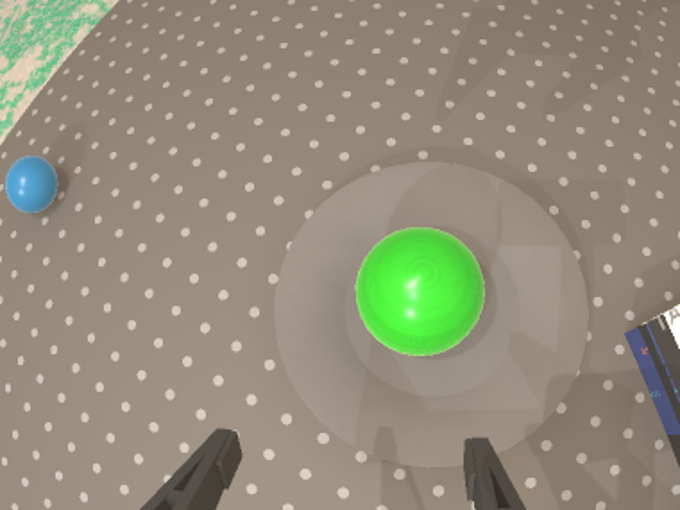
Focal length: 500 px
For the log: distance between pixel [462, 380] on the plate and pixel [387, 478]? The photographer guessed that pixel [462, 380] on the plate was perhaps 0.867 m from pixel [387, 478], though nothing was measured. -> approximately 0.071 m
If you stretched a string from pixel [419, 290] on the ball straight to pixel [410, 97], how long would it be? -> approximately 0.176 m
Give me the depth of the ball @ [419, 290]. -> approximately 0.222 m
